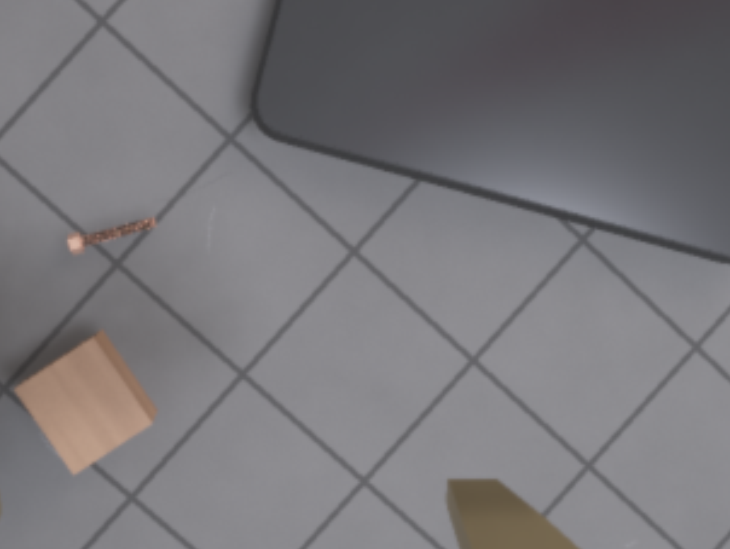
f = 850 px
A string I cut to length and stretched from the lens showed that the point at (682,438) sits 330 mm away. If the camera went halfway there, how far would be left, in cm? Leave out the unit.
16.5

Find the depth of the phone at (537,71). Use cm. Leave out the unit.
29.9

